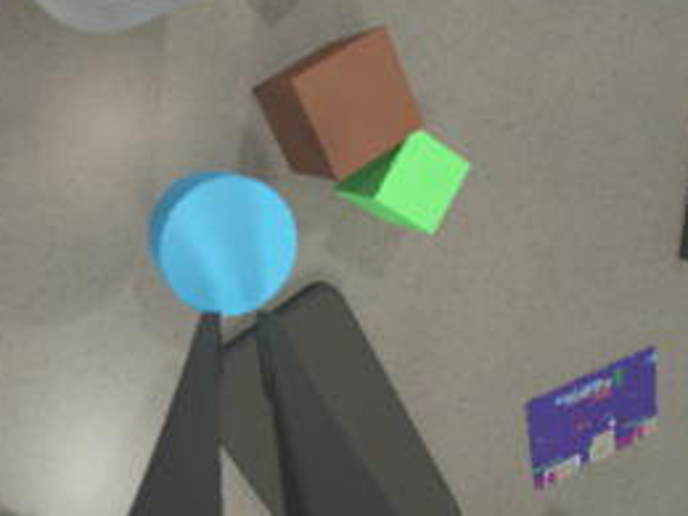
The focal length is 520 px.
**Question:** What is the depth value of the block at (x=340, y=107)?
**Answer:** 0.166 metres.

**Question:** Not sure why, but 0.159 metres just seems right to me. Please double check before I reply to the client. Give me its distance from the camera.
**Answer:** 0.166 metres.

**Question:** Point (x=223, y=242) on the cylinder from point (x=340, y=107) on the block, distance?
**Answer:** 0.057 metres.

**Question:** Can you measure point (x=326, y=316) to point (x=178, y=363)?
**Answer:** 0.062 metres.

